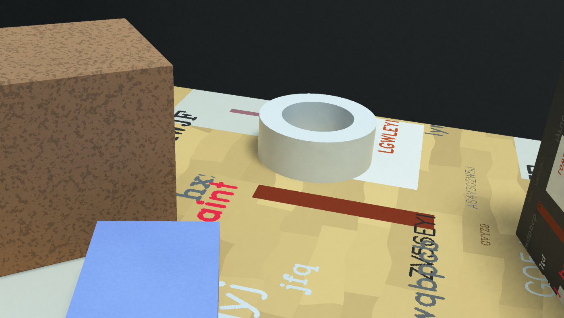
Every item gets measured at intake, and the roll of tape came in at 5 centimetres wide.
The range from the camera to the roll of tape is 26 centimetres.
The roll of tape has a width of 5 centimetres.
